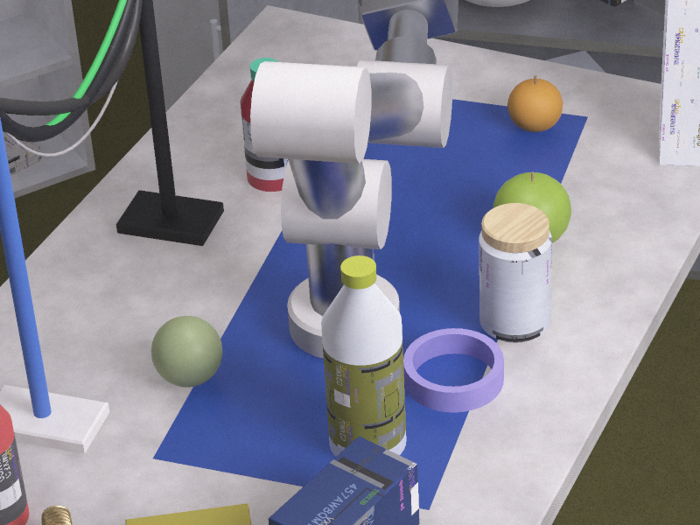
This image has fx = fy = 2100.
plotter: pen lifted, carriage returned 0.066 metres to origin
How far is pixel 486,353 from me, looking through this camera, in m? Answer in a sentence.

The range from the camera to pixel 486,353 is 1.97 metres.

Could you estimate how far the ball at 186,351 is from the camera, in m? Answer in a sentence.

Measured from the camera, the ball at 186,351 is 1.93 metres away.

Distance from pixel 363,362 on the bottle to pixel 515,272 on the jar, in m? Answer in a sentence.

Taking depth into account, pixel 515,272 on the jar and pixel 363,362 on the bottle are 0.22 metres apart.

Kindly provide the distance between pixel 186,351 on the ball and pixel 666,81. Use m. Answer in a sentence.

The 3D distance between pixel 186,351 on the ball and pixel 666,81 comes to 0.59 metres.

